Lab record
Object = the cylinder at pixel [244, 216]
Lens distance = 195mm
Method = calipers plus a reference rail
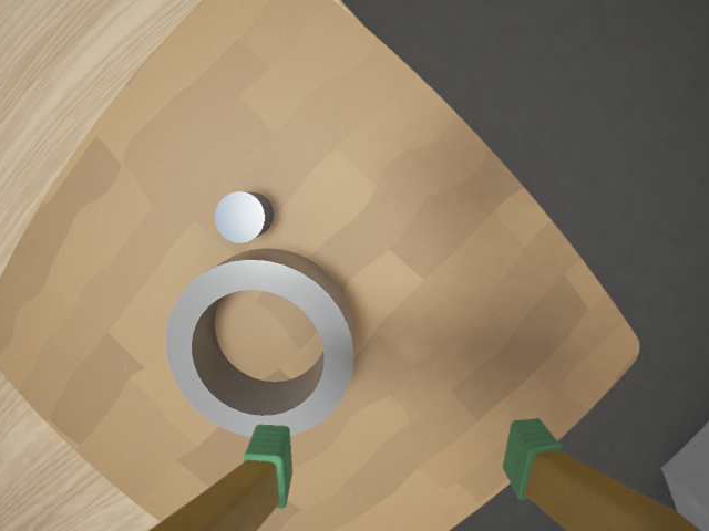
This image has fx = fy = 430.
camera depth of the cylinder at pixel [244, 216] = 195mm
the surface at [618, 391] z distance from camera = 956mm
